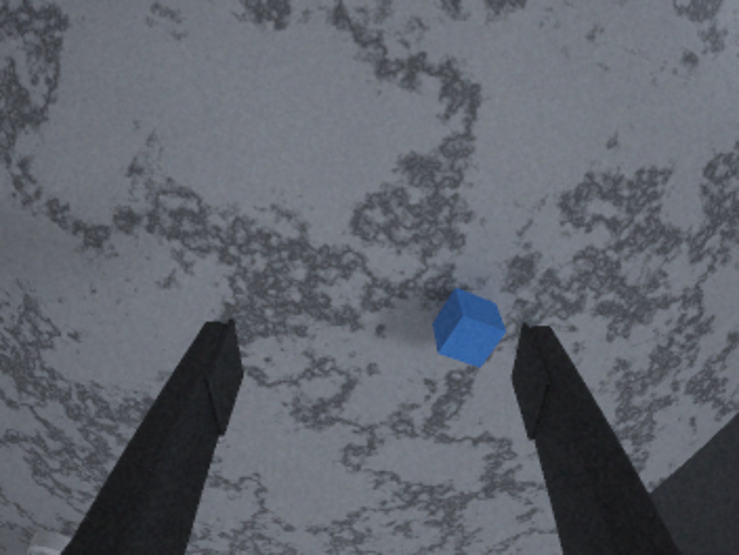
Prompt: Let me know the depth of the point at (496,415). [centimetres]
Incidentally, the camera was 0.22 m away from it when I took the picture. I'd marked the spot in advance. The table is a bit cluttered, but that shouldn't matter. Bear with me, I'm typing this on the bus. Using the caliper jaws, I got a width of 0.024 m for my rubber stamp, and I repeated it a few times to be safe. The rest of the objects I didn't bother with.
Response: 22 centimetres.

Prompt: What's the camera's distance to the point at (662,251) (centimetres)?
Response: 17.8 centimetres.

